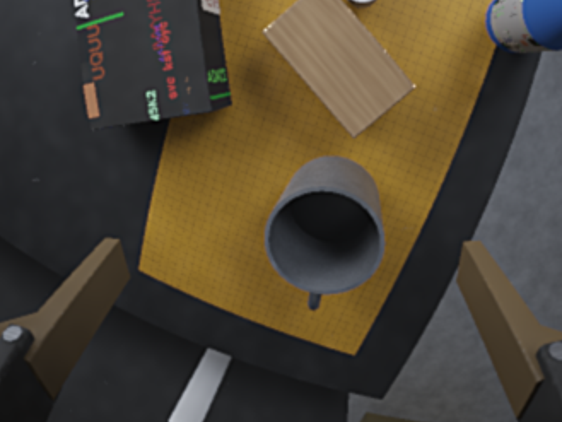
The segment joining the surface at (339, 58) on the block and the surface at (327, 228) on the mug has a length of 15.8 centimeters.
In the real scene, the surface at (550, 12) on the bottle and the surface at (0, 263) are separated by 86.7 centimeters, point to point.
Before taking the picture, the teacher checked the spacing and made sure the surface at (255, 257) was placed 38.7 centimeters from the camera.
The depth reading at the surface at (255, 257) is 38.7 centimeters.
